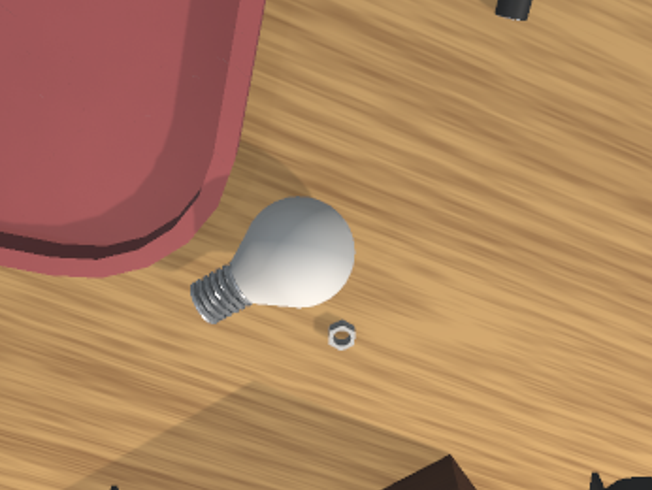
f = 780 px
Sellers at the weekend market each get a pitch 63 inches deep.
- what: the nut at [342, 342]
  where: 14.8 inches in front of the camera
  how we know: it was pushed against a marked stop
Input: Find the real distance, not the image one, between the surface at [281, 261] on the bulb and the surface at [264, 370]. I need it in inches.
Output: Straight line: 3.7 inches.
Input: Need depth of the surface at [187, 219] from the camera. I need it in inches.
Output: That's 13.1 inches.
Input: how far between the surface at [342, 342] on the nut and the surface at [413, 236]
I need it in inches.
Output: It comes to 2.5 inches.
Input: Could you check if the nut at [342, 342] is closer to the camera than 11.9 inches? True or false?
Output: False
